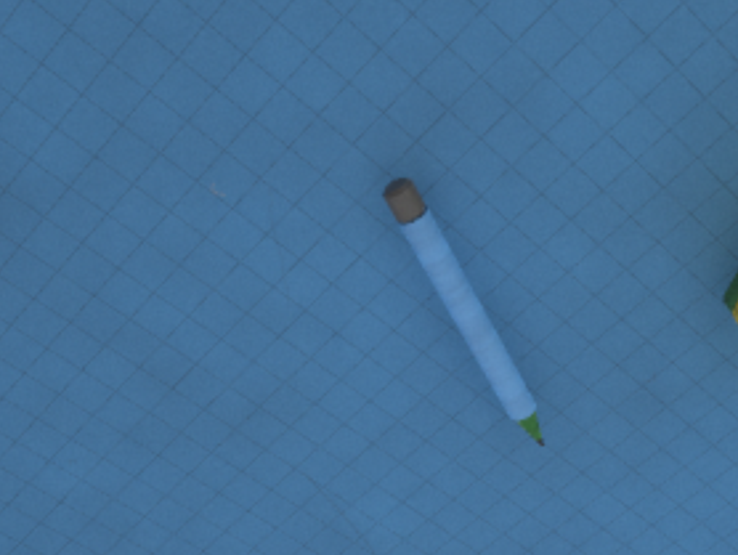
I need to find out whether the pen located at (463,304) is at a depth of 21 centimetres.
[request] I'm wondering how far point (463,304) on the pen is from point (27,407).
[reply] Close to 12 centimetres.
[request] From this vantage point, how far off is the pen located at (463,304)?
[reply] Roughly 22 centimetres from the viewpoint.
